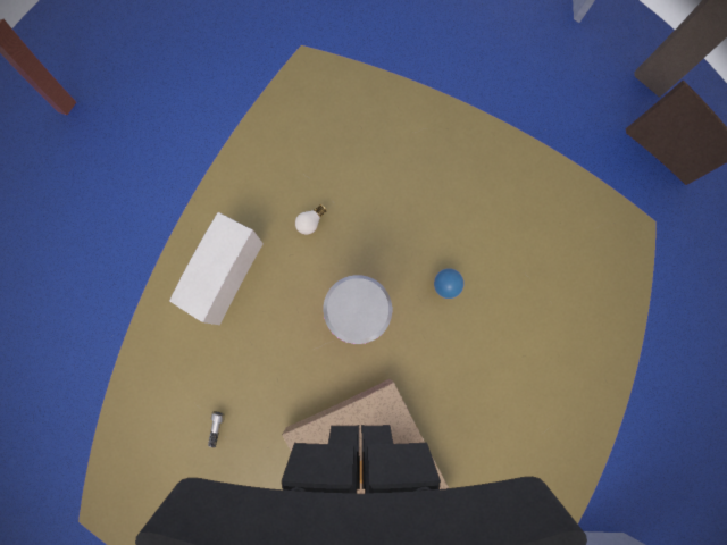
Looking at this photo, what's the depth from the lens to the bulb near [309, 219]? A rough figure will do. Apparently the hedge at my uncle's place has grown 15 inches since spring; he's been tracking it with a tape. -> about 17 inches
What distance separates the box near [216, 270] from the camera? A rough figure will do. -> about 15 inches
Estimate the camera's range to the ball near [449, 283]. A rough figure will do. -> about 16 inches
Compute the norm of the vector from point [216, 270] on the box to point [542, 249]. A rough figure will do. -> about 18 inches
